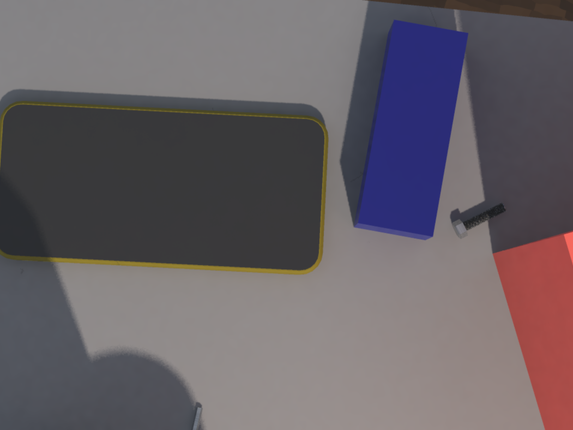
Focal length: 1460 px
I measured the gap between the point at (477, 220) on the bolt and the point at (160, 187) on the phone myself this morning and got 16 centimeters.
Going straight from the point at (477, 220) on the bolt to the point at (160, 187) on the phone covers 16 centimeters.
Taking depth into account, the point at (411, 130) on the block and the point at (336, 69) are 6 centimeters apart.
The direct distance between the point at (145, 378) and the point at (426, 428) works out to 14 centimeters.
